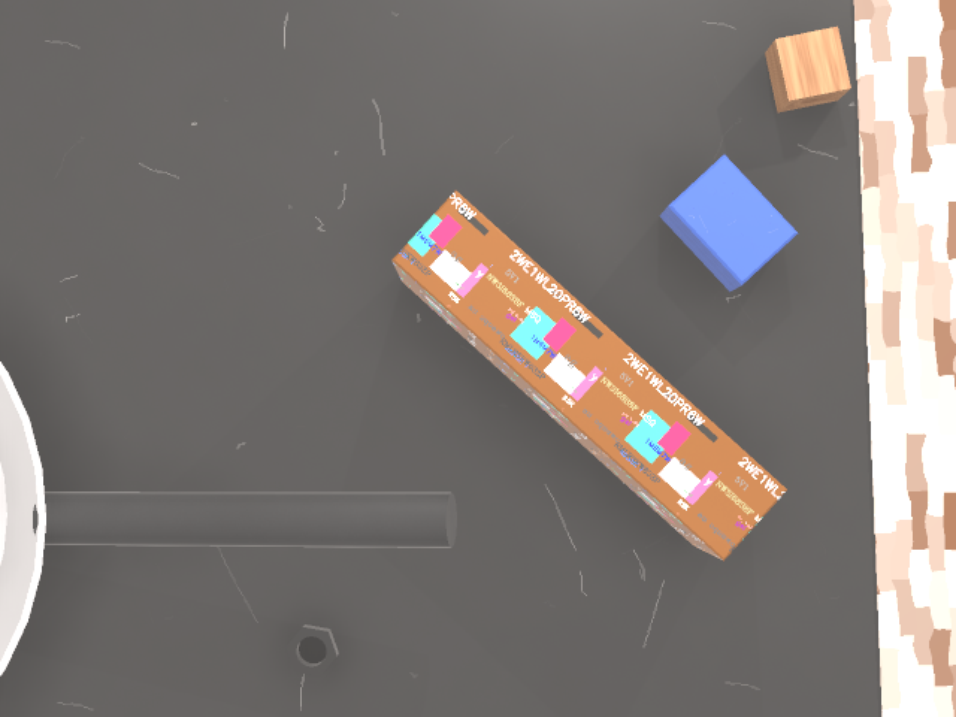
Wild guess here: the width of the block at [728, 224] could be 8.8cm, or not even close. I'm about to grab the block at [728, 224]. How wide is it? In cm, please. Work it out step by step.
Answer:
Depth: about 71.5 cm
Edge pixels: (692, 185), (764, 263)
Size in pixels = sqrt((764 - 692)^2 + (263 - 185)^2) = 106 px
Focal length: about 1720 px
True size = depth * size in pixels / focal length = 71.5 * 106 / 1720 = 4.4 cm
